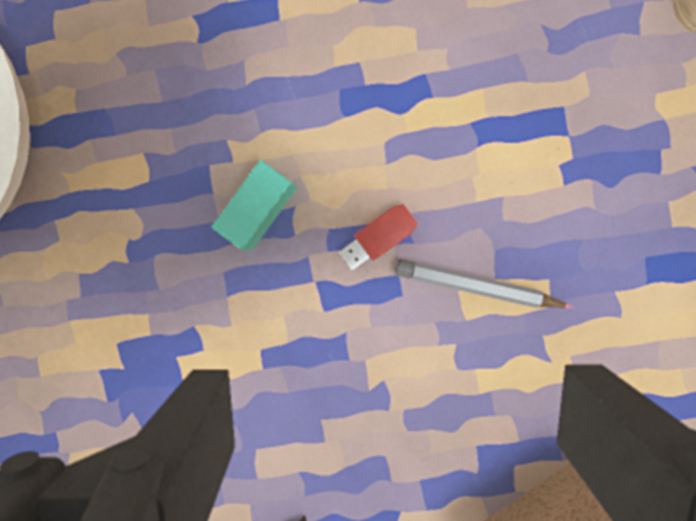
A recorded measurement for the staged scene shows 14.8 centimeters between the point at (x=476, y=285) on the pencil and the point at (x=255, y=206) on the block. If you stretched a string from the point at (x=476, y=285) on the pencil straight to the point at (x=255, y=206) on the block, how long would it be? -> 14.8 centimeters
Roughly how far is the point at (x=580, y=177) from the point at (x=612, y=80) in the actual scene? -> 6.4 centimeters
